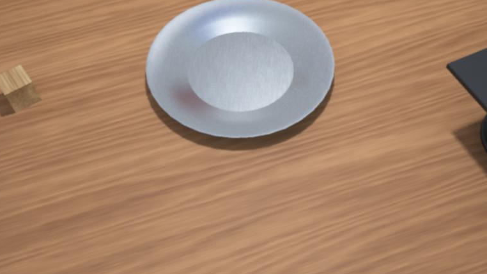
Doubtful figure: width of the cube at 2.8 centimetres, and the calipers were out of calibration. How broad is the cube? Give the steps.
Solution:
Depth ~ 67.0 cm
Edges: (5, 95), (31, 80)
Apparent size = sqrt((31 - 5)**2 + (95 - 80)**2) = 30 px
Focal length ~ 540 px
Actual size = depth * apparent size / focal length = 67.0 * 30 / 540 = 3.7 cm
